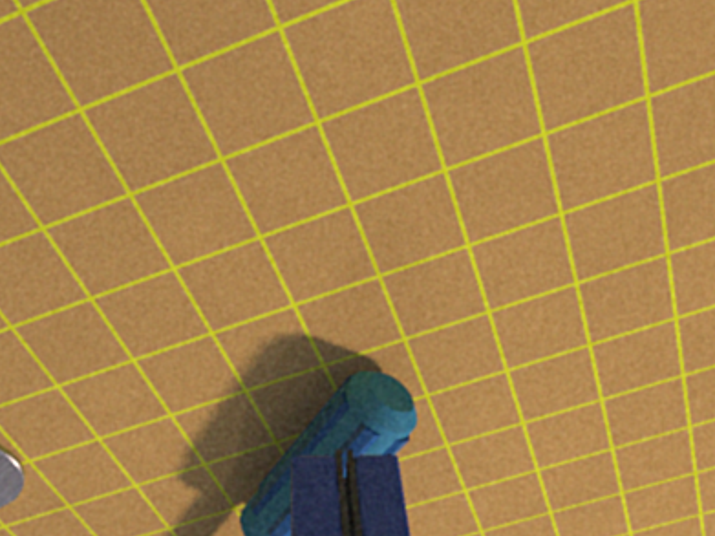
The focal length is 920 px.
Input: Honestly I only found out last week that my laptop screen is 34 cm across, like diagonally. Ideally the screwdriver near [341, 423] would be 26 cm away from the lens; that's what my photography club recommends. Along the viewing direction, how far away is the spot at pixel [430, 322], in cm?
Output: 19.7
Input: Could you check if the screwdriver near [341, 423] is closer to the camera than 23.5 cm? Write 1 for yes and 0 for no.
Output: 1
